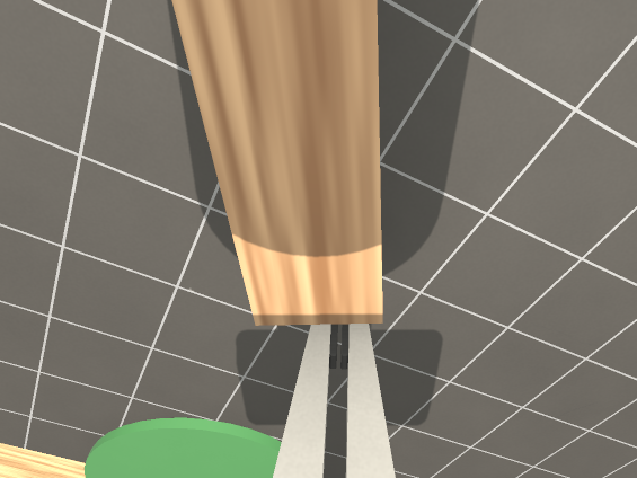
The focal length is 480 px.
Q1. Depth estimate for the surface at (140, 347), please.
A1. Around 15.4 cm.

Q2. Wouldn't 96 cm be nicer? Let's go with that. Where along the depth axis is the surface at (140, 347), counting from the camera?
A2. Close to 15.4 cm.

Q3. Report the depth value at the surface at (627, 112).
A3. Around 9.4 cm.

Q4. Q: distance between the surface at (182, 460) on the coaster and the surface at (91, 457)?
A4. My estimate is 3.4 cm.

